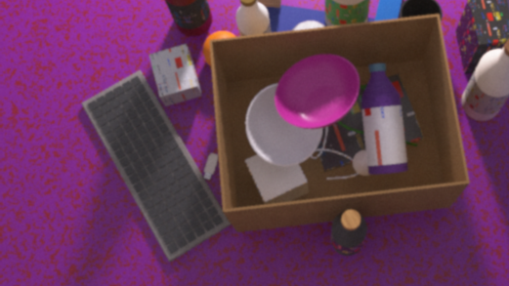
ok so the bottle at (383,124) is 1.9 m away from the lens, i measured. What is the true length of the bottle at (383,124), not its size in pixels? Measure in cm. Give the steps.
Distance from the camera ≈ 190.0 cm (given)
Edges: (376, 63), (388, 172)
Span in the image = sqrt((388 - 376)^2 + (172 - 63)^2) = 110 px
Focal length ≈ 810 px
Real span = distance from the camera * span in the image / focal length = 190.0 * 110 / 810 = 25.8 cm
